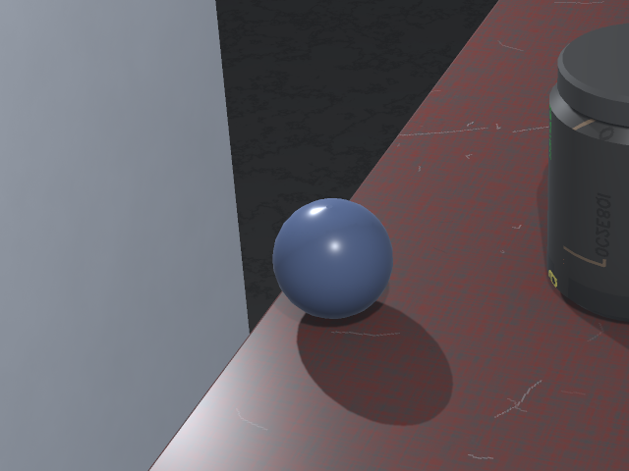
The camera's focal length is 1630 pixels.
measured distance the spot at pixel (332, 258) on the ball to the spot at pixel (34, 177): 338 mm
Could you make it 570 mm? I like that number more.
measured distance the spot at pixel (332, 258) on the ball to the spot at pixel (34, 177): 338 mm
